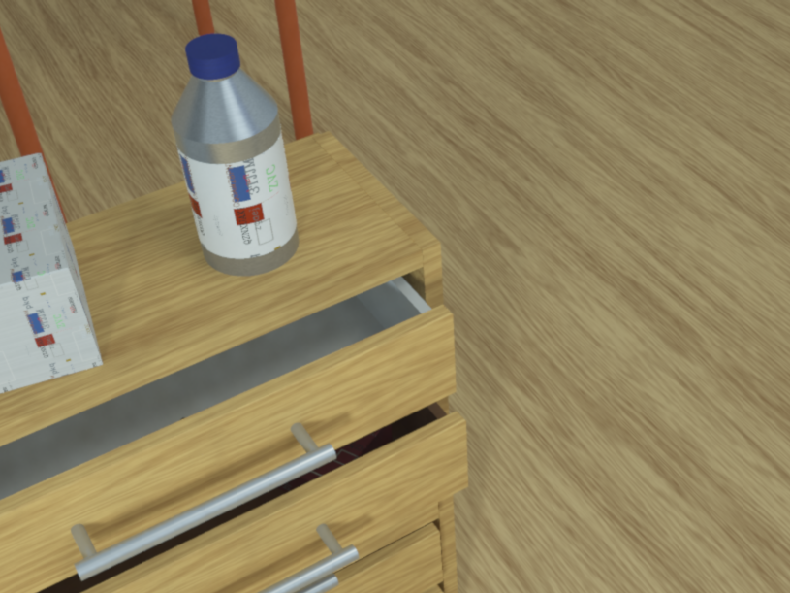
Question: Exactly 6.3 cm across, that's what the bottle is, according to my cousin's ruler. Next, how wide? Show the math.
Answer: True span = 6.3 cm (given)
So the width is 6.3 cm.
